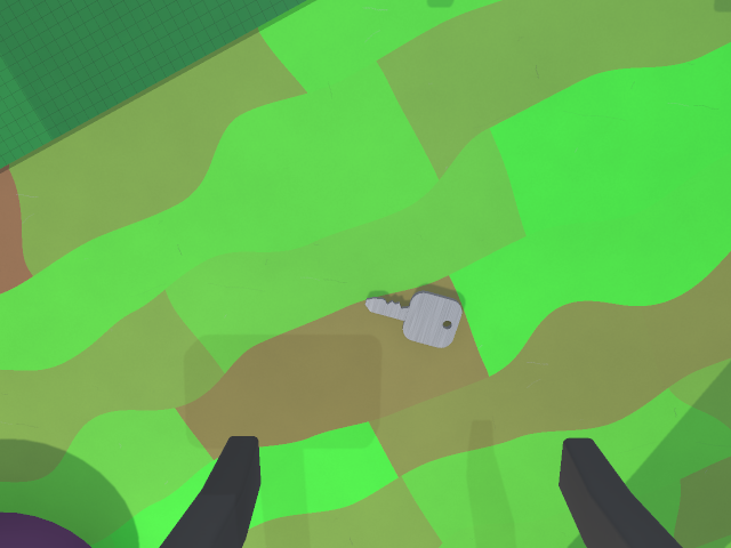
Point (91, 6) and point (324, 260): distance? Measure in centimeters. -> 98 cm.
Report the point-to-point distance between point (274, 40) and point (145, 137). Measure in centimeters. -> 7 cm.
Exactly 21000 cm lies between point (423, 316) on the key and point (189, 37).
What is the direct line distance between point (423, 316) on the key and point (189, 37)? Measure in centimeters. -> 21000 cm can't be right. It looks like about 93 cm.
